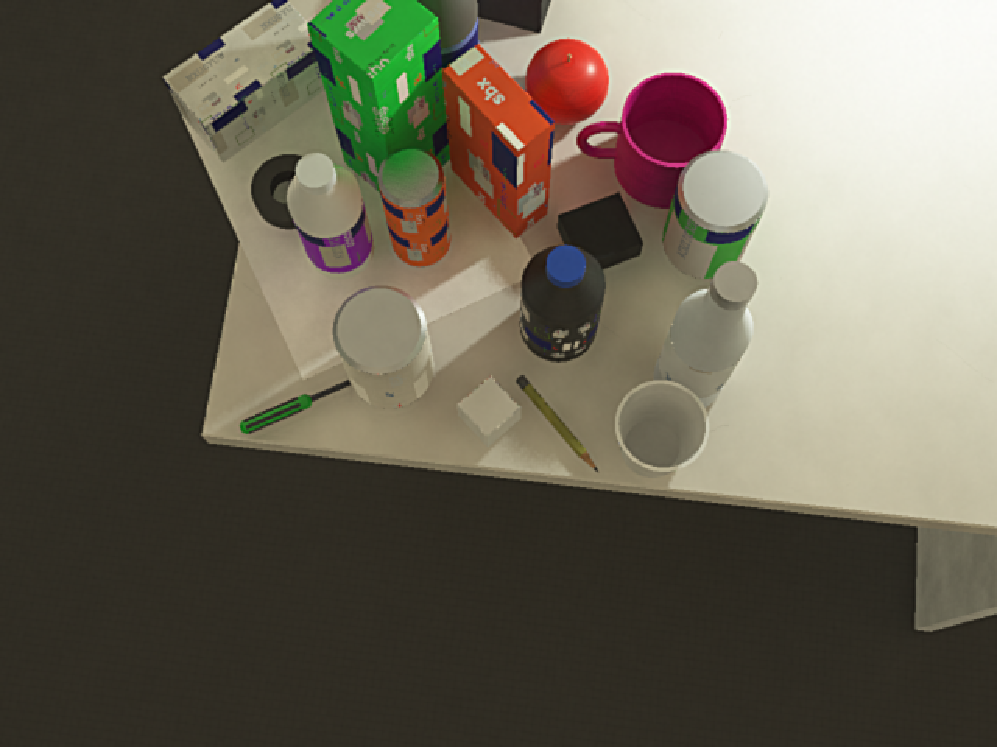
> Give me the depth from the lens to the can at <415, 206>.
971 millimetres
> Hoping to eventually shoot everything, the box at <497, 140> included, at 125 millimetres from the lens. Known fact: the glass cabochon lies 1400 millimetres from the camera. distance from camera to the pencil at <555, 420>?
1046 millimetres
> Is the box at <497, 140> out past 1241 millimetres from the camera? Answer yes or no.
no
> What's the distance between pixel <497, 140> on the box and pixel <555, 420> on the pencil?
243 millimetres
